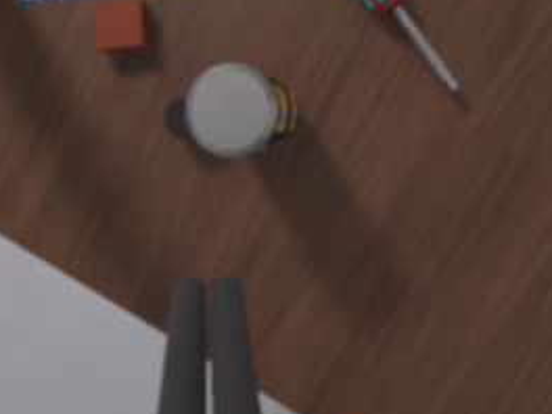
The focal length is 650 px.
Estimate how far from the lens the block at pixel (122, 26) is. 0.47 m
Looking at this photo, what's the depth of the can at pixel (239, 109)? 0.36 m
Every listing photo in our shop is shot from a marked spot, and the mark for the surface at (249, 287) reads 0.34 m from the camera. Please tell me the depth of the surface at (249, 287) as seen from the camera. 0.34 m
